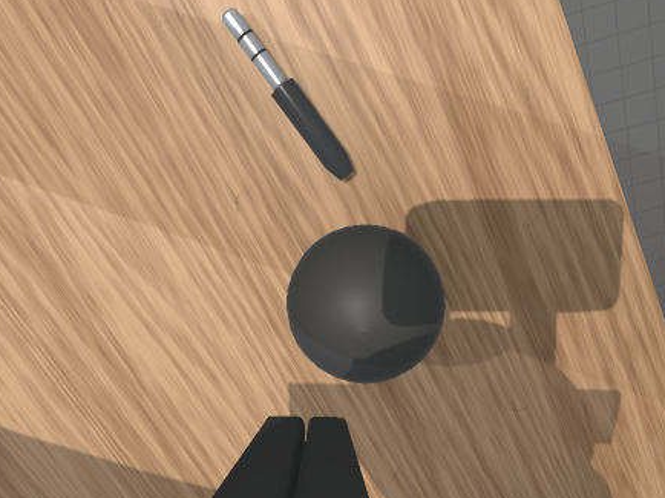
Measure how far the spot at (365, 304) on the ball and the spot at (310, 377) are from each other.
~8.3 cm
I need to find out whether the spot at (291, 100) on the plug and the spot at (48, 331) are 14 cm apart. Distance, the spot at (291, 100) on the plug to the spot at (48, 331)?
~15.1 cm
